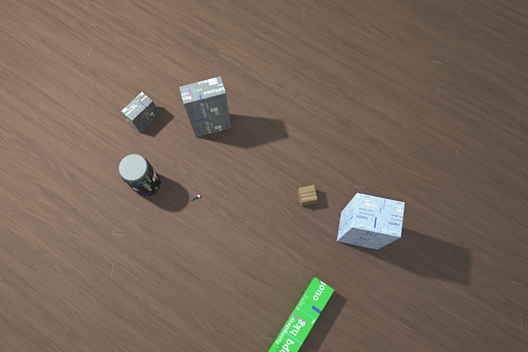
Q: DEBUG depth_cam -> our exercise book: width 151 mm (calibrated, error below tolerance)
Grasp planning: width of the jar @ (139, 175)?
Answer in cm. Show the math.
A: Distance ≈ 88.5 cm
Endpoints: (129, 185), (150, 164)
Span in pixels = √((150 − 129)² + (185 − 164)²) = 30 px
Focal length ≈ 440 px
True span = distance × span in pixels / focal length = 88.5 × 30 / 440 = 6.0 cm
